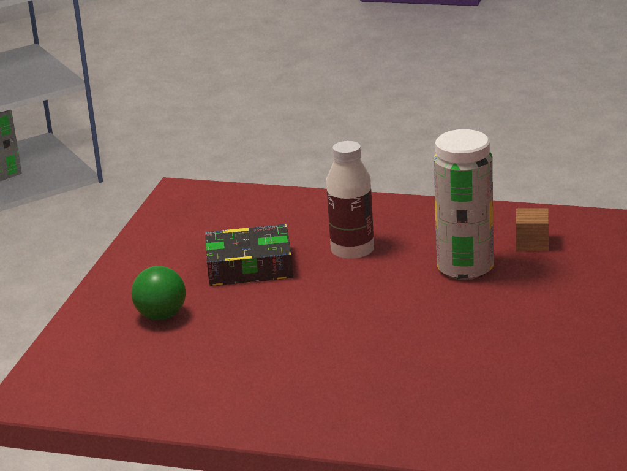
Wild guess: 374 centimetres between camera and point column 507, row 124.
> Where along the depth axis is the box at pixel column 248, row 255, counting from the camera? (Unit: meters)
approximately 1.76 meters
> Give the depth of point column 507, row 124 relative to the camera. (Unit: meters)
approximately 3.78 meters
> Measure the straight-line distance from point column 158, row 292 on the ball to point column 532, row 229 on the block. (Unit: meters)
approximately 0.42 meters
